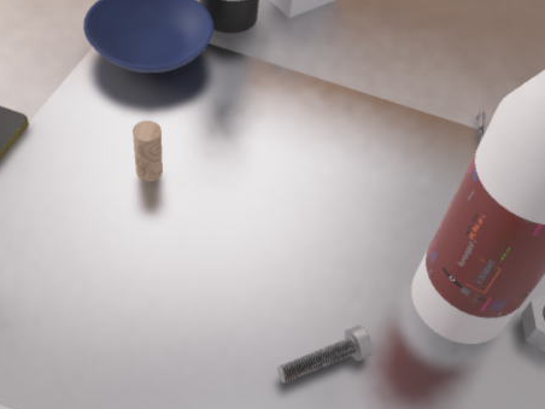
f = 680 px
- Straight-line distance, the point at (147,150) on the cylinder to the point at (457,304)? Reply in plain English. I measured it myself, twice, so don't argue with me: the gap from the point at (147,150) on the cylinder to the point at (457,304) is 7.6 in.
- I get 7.6 in.
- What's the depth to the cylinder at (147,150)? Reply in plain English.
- That's 15.7 in.
